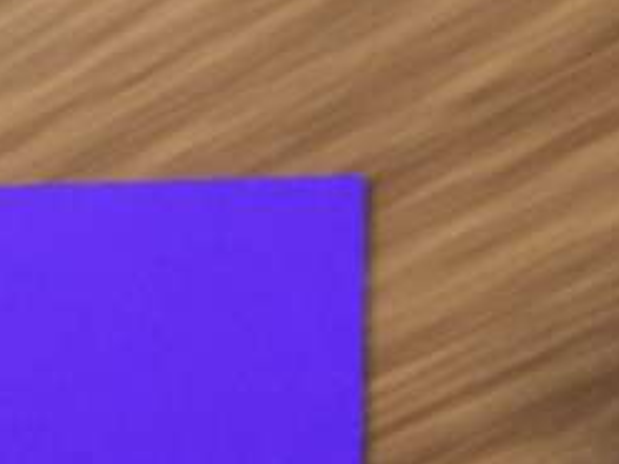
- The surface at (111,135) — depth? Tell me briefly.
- I'd estimate 85 mm.
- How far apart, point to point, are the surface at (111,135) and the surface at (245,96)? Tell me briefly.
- My estimate is 16 mm.
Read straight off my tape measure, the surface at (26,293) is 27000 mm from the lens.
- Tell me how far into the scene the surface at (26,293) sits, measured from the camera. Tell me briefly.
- That 27000 mm doesn't fit this picture. I'd estimate 87 mm.
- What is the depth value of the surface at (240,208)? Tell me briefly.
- 86 mm.
